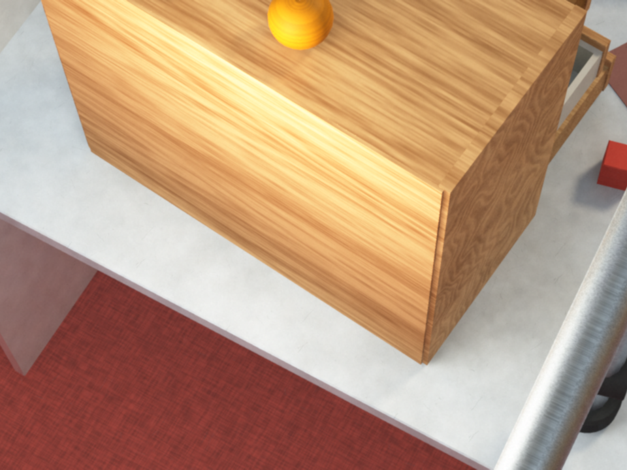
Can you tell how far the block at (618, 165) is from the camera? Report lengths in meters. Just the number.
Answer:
1.79
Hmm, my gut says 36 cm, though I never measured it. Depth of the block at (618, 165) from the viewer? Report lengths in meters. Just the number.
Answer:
1.79
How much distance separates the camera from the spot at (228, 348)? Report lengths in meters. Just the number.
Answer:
2.55
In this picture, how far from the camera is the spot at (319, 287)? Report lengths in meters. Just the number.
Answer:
1.74
